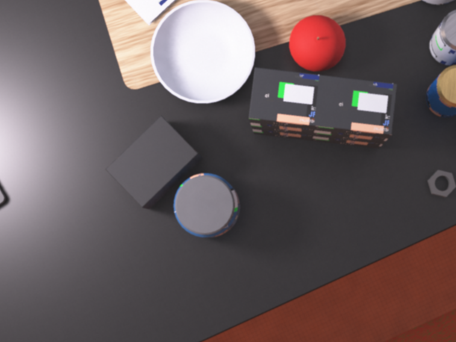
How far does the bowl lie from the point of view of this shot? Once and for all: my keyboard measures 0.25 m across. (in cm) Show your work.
Real size ≈ 13.7 cm
Endpoints: (150, 51), (254, 51)
Size in pixels = 254 − 150 = 104 px
Focal length ≈ 1270 px
Distance from the camera = focal length × real size ÷ size in pixels = 1270 × 13.7 ÷ 104 = 167.3 cm
